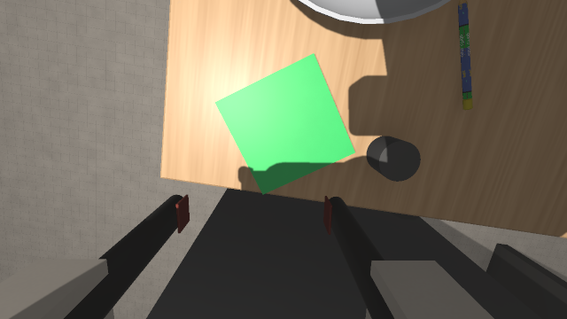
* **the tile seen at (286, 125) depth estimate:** 0.237 meters
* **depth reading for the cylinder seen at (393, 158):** 0.215 meters
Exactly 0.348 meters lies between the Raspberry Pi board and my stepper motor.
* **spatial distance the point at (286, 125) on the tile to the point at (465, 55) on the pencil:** 0.167 meters
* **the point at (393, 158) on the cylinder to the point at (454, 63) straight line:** 0.106 meters
